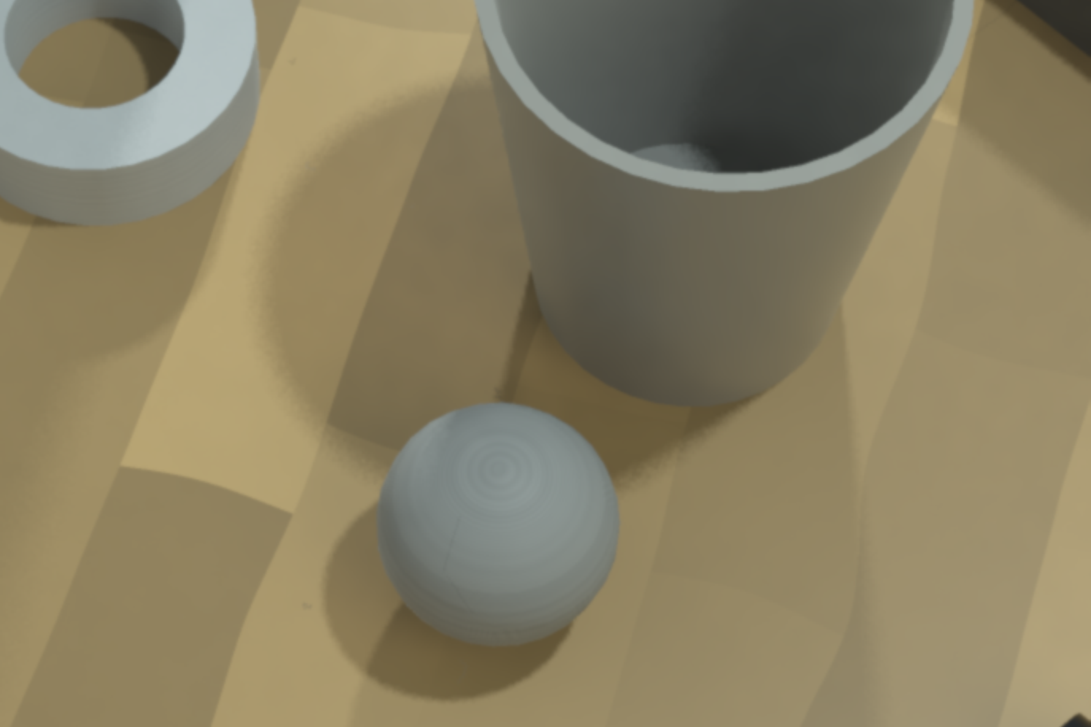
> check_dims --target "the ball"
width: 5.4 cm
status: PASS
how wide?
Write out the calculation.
Real size = 5.4 cm (from the question)
So the width is 5.4 cm.
